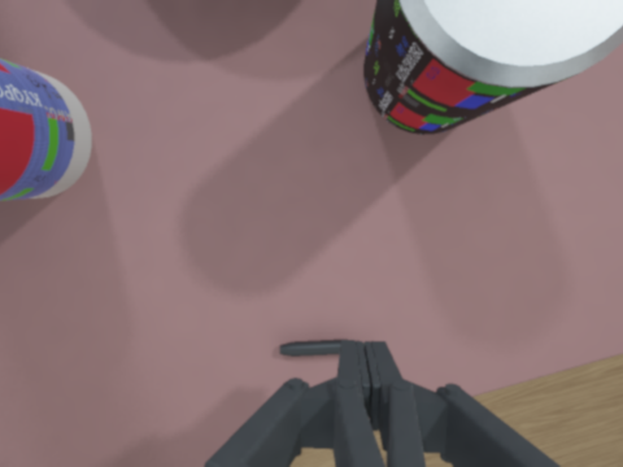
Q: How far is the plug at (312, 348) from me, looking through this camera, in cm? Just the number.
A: 22.9
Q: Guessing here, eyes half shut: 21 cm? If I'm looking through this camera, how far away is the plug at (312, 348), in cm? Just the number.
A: 22.9
